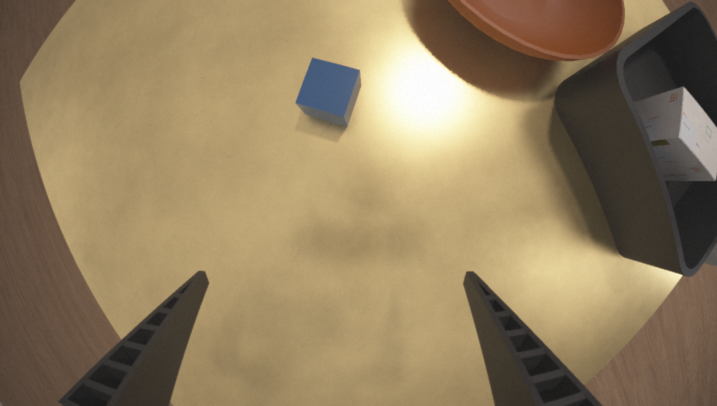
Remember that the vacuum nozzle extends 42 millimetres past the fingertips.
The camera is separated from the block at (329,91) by 188 millimetres.
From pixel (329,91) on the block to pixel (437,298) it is 166 millimetres.
